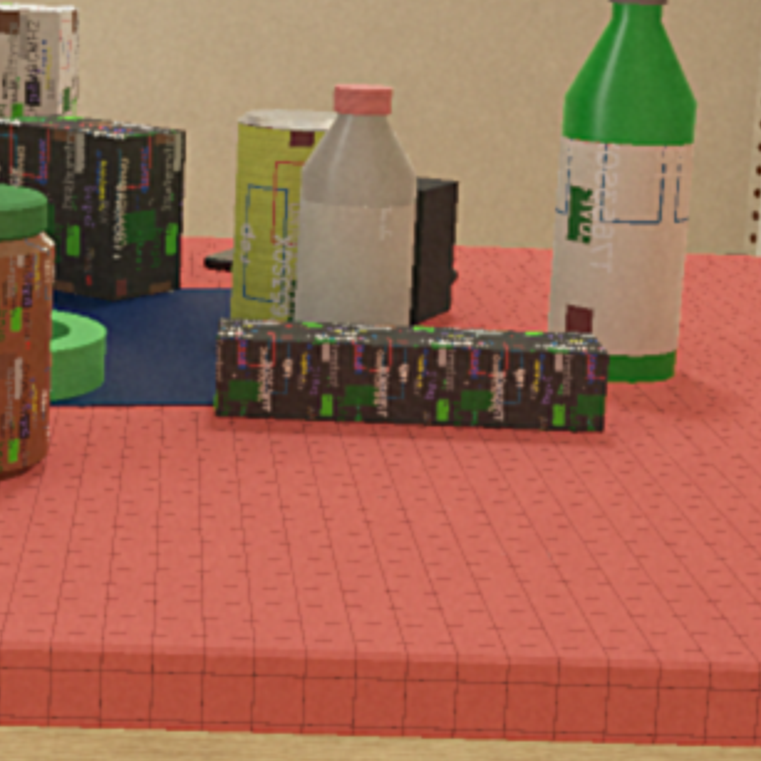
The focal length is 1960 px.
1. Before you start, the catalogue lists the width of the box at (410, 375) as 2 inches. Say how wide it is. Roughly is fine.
2 inches
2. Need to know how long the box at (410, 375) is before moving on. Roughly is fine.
8 inches
